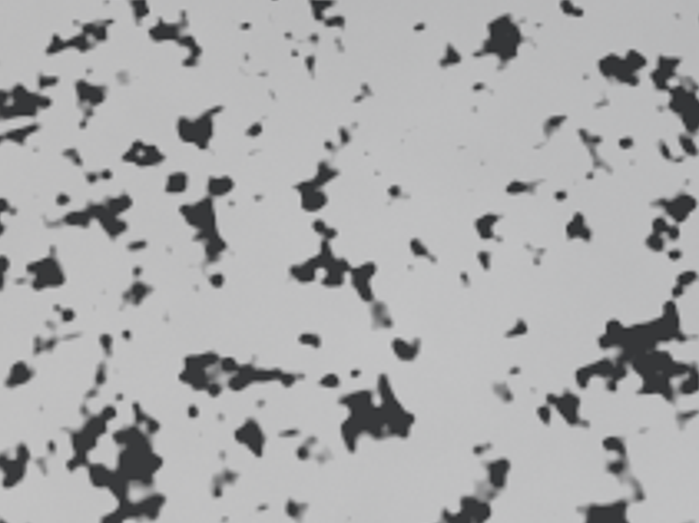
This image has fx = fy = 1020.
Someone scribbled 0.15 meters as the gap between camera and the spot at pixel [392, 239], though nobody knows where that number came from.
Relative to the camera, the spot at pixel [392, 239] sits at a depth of 0.2 meters.
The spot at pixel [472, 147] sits 0.21 meters from the camera.
